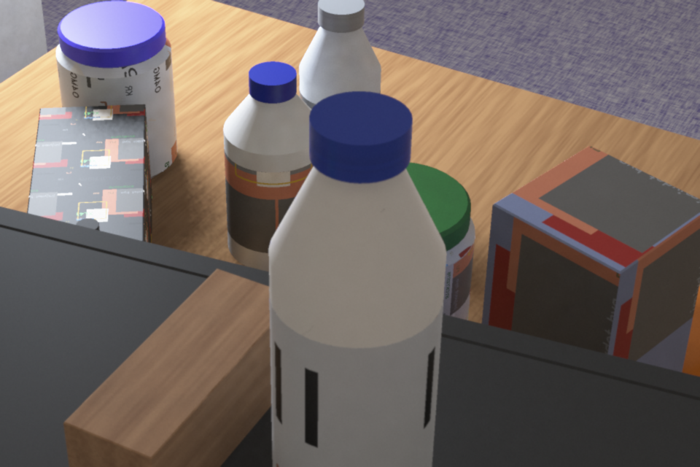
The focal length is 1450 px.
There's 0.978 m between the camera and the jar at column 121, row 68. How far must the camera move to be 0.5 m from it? 0.478 m.
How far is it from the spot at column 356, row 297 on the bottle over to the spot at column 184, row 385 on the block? Approximately 0.103 m.
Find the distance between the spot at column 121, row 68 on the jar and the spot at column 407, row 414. Approximately 0.572 m.
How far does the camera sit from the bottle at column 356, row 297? Approximately 0.426 m.
